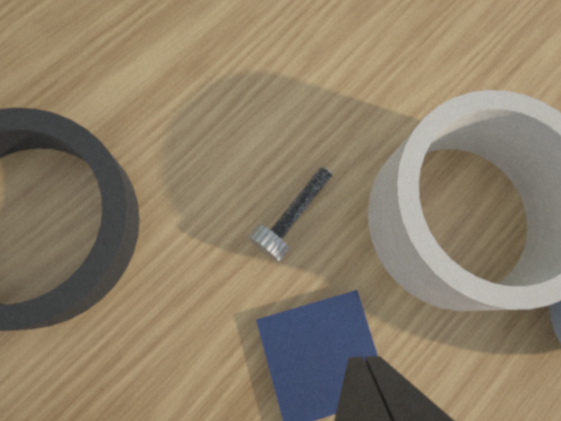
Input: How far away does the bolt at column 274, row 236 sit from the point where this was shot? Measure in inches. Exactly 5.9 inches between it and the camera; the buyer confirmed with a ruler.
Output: 5.9 inches
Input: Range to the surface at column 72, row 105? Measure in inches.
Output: 6.7 inches
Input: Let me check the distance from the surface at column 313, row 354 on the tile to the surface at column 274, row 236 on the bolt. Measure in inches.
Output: 1.6 inches
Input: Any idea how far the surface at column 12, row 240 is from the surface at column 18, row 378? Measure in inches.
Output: 1.8 inches
